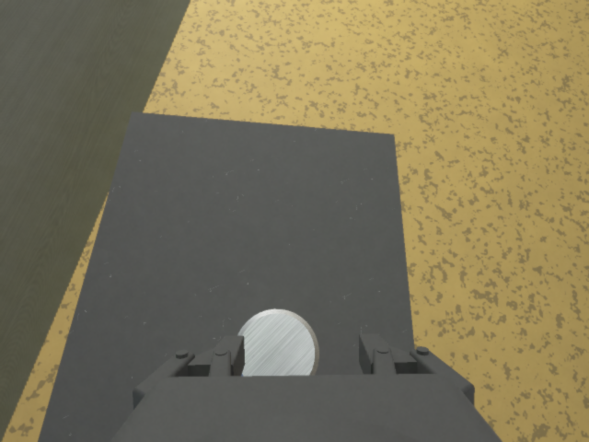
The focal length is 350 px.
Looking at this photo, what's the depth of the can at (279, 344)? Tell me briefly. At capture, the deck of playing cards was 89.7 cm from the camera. Roughly 26.8 cm from the viewpoint.
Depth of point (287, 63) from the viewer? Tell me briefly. I'd say 55.3 cm.
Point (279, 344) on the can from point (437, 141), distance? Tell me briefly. approx 39.4 cm
